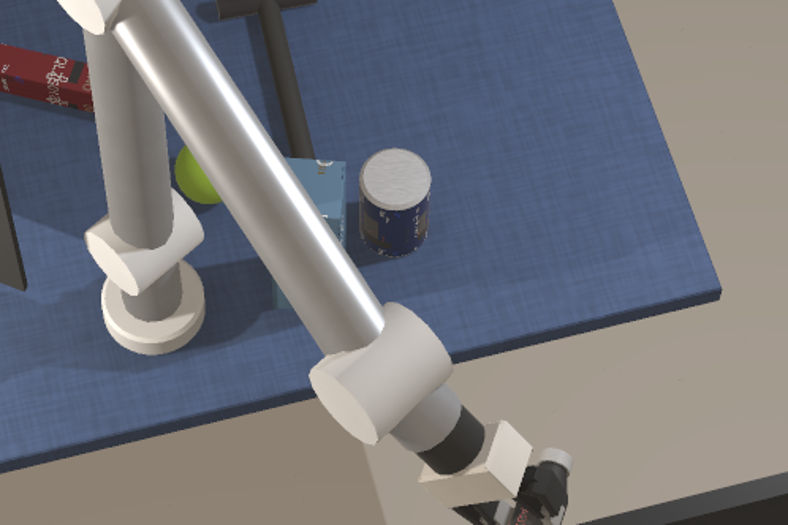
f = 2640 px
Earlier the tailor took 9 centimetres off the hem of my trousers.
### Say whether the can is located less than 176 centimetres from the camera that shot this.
no

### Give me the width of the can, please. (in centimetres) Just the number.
7

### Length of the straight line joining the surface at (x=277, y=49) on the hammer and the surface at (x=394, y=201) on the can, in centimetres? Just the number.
28

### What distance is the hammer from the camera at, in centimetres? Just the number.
290

